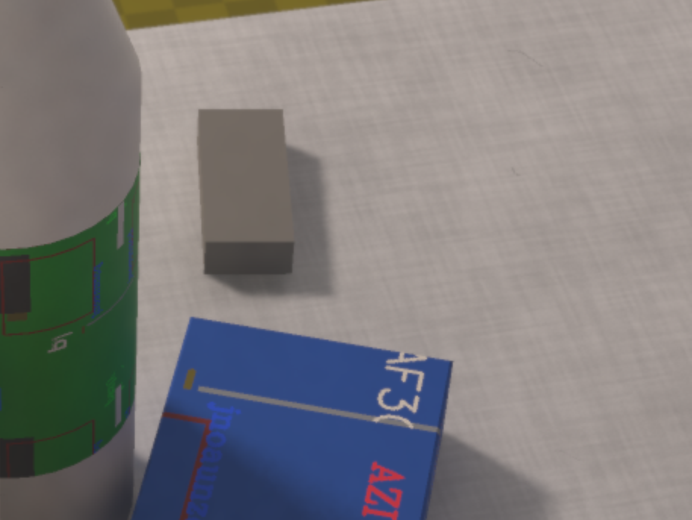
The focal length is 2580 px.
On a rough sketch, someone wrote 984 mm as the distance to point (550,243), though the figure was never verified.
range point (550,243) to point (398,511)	135 mm
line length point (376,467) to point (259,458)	28 mm
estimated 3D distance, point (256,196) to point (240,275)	23 mm
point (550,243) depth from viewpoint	728 mm
